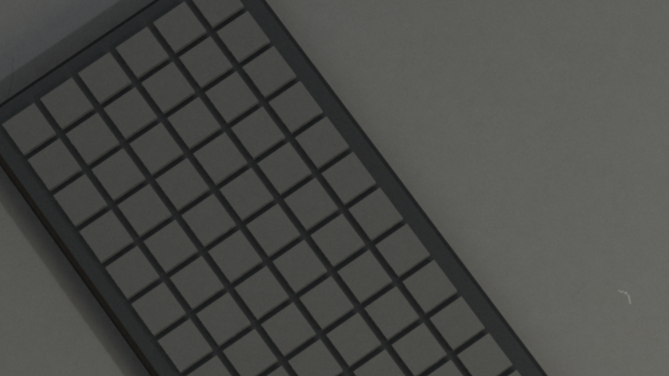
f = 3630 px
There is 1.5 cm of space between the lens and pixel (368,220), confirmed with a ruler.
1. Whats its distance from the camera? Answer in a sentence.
I think there's been a mix-up: it looks like 1.49 m, not 1.5 cm.
